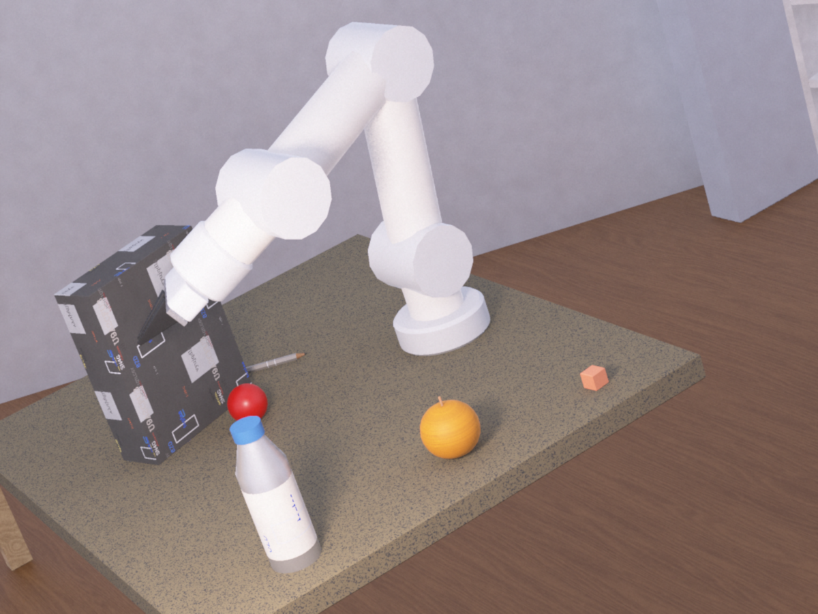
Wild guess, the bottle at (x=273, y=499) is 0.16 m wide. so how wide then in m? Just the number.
0.05
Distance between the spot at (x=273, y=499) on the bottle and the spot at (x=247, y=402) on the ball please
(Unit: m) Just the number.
0.34
